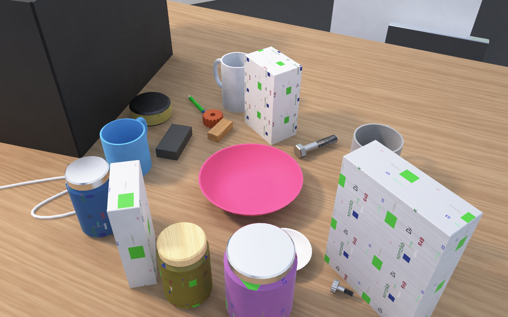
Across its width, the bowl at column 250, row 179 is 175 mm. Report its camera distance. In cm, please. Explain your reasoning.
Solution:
Actual size ≈ 17.5 cm (from the question)
Endpoints: (198, 179), (303, 179)
Size in the image = 303 − 198 = 105 px
Focal length ≈ 440 px
Depth = focal length × actual size ÷ size in the image = 440 × 17.5 ÷ 105 = 73.3 cm
